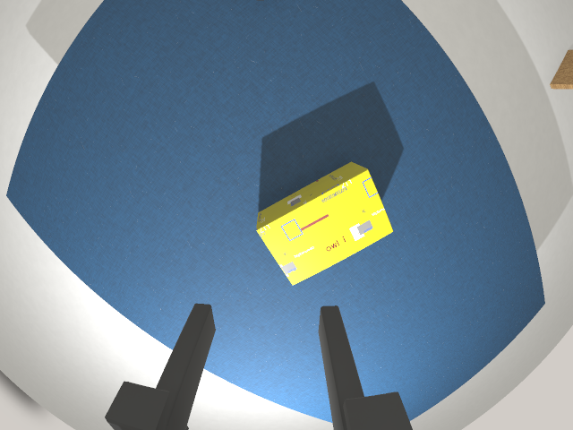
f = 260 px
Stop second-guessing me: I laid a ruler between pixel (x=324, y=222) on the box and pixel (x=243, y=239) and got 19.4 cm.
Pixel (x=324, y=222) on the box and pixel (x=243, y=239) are 19.4 cm apart.
